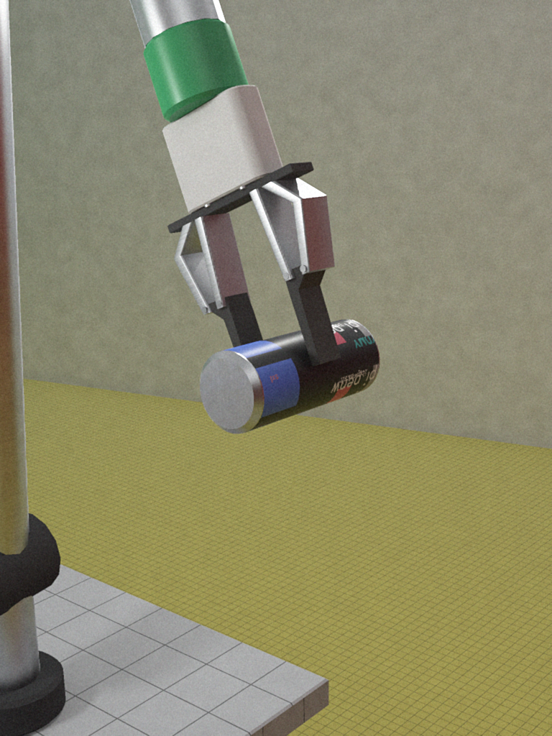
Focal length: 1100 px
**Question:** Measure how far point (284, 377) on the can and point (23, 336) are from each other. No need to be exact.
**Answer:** It's about 448 cm.

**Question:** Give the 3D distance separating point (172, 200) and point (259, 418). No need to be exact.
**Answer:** Looks like 390 cm.

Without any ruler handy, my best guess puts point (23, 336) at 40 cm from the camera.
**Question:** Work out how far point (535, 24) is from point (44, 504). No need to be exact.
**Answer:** Around 229 cm, point to point.

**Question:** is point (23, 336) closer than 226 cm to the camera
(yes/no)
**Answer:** No.

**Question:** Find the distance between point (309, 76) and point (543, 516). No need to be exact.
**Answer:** Around 181 cm, point to point.

